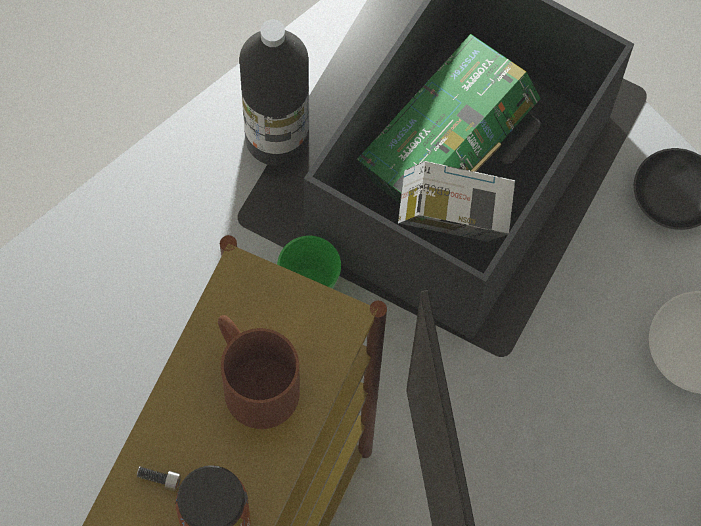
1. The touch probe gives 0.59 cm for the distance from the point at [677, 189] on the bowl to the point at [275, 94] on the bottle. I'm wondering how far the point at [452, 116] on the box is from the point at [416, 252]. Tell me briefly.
Looks like 0.19 meters.
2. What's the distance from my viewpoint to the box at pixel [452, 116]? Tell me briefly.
Its depth is about 2.51 meters.
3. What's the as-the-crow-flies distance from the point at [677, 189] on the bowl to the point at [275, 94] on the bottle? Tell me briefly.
About 0.59 meters, going by the photo. Is 0.59 cm a typo?
